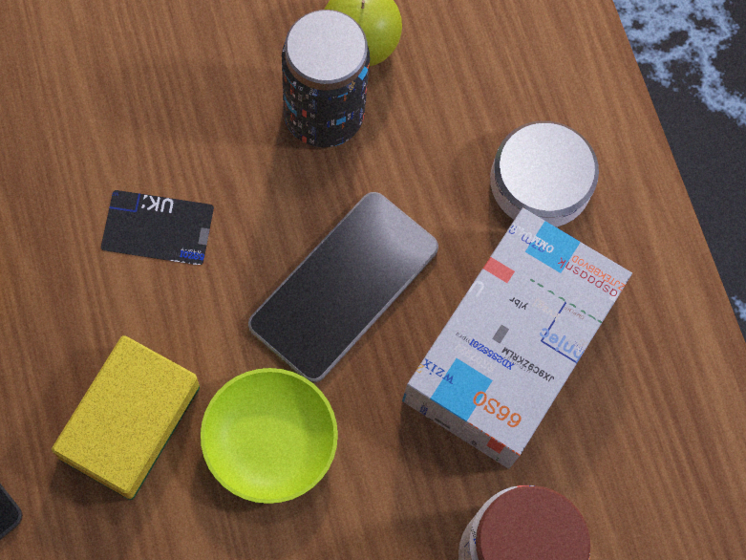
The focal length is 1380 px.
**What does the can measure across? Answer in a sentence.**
Edge to edge, the can spans 8.5 centimeters.

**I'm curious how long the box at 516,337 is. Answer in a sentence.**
The longest visible dimension of the box at 516,337 is 17.8 centimeters.

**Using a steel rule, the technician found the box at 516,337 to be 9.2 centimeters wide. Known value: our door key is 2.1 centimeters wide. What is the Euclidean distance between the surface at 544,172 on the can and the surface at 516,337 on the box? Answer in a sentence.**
The distance from the surface at 544,172 on the can to the surface at 516,337 on the box is 14.1 centimeters.

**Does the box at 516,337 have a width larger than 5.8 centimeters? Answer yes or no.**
Yes

